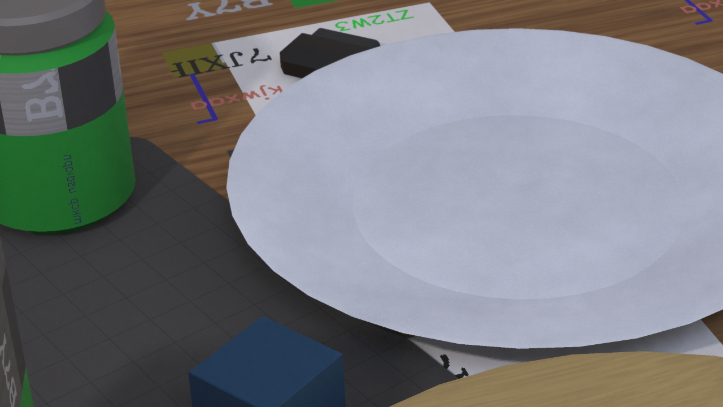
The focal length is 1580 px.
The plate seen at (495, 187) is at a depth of 639 millimetres.
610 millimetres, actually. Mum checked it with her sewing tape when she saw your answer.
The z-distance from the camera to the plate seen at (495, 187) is 610 millimetres.
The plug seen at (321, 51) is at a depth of 697 millimetres.
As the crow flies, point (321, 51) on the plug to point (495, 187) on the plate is 127 millimetres.
